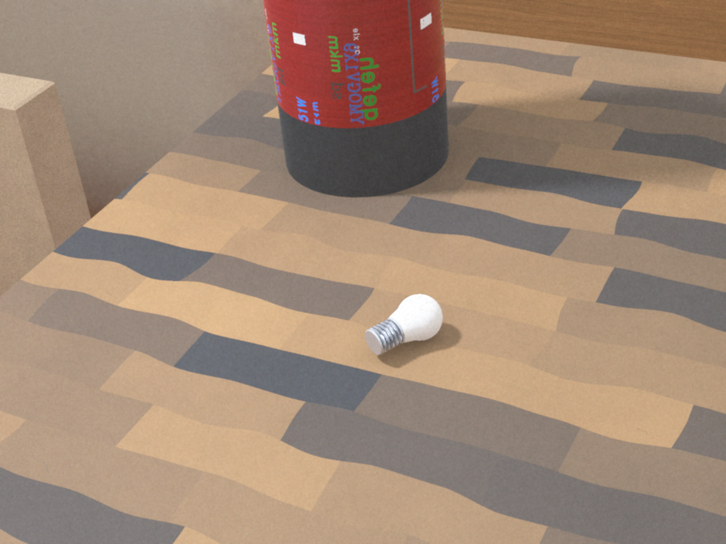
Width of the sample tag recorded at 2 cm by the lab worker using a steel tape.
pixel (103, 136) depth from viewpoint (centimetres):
204.1
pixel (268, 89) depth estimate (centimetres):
69.2
